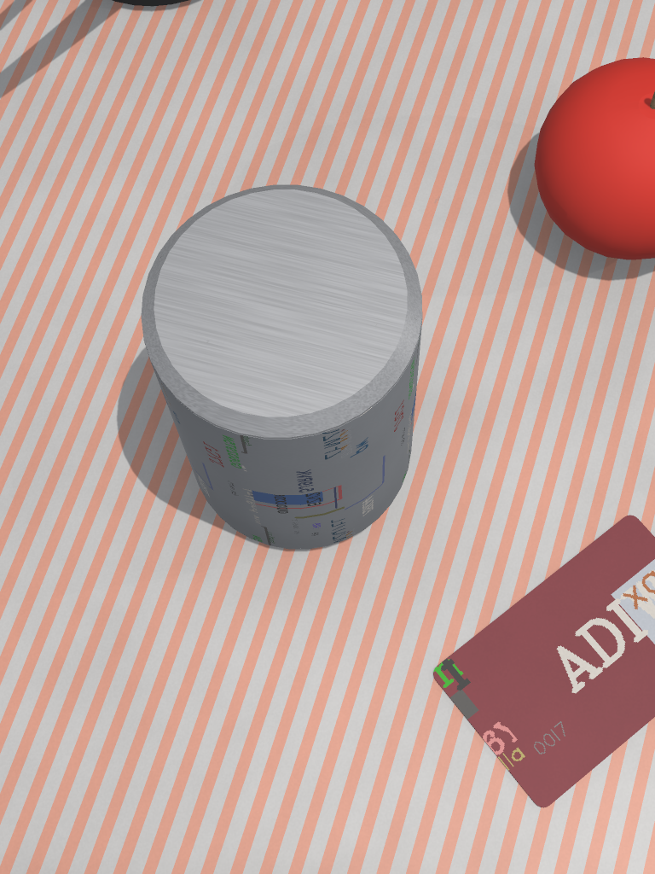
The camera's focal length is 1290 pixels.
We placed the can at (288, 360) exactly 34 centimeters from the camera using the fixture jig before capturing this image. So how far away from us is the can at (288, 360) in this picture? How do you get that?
Distance = 34.0 cm (given)
No estimate is needed, so the answer is 34.0 cm.
